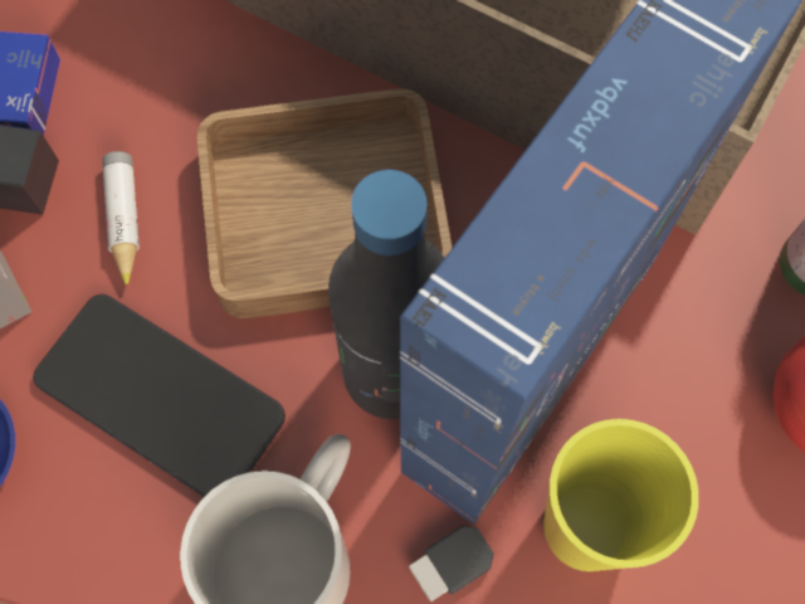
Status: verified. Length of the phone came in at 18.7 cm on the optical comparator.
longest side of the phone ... 18.7 cm.
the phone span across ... 9 cm.
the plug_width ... 3.7 cm.
